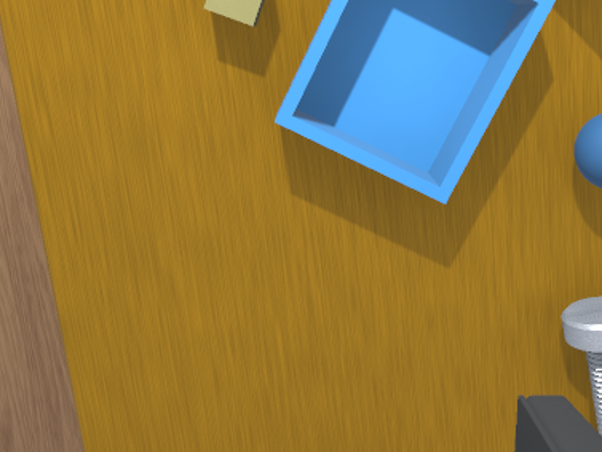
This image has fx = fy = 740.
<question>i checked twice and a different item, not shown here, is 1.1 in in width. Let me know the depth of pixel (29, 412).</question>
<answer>54.2 in.</answer>
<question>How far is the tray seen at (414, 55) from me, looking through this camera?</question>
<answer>14.5 in.</answer>
